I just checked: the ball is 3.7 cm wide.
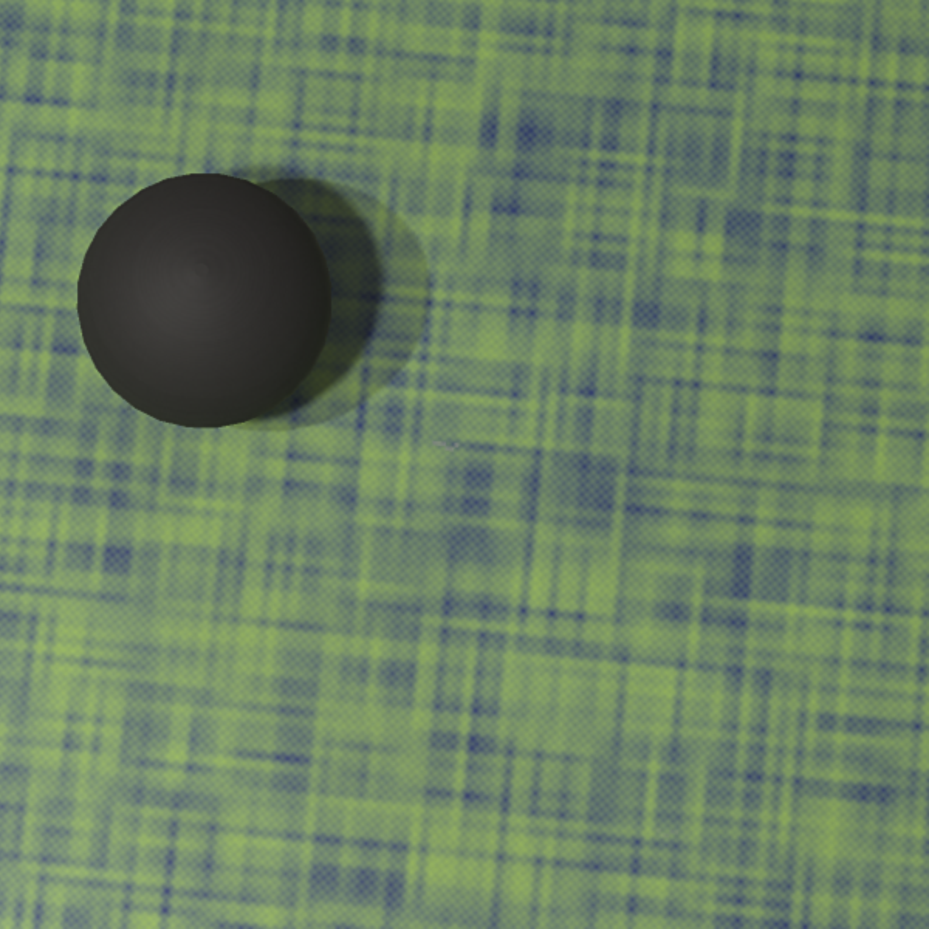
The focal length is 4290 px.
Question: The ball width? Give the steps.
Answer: Real span ≈ 3.7 cm (your figure)
Answer: 3.7 cm
